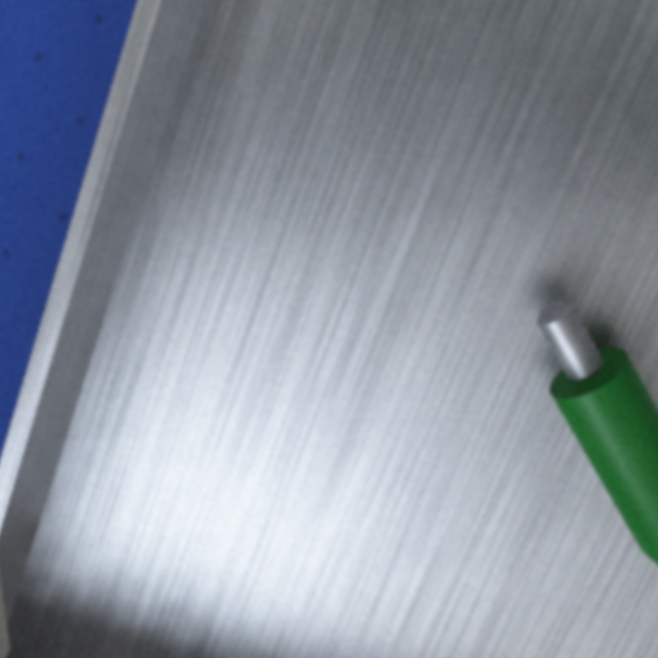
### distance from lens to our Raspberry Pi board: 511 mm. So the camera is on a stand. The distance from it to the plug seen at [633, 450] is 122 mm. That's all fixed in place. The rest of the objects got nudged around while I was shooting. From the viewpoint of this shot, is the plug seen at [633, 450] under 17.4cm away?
yes

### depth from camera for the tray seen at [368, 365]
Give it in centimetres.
~13cm

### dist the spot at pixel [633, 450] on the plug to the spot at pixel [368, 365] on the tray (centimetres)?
~3.1cm

